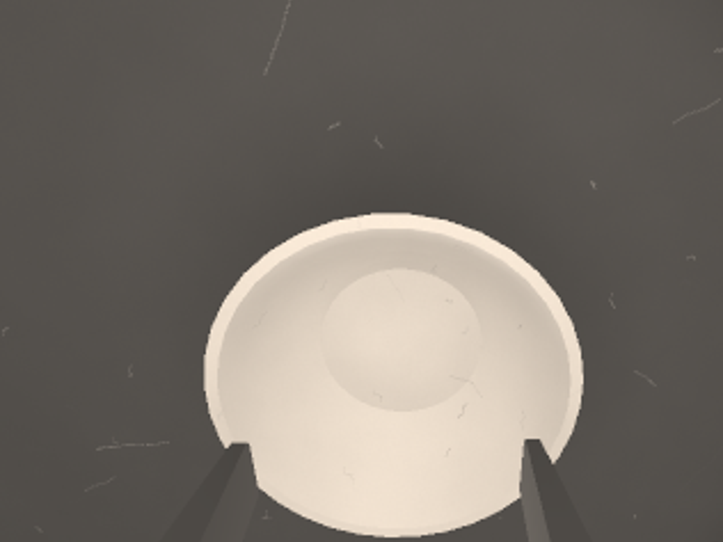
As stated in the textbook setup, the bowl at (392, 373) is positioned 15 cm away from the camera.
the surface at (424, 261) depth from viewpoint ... 13.5 cm
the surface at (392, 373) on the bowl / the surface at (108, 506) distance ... 10.6 cm
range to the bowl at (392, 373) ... 15 cm
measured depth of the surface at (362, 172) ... 13.5 cm
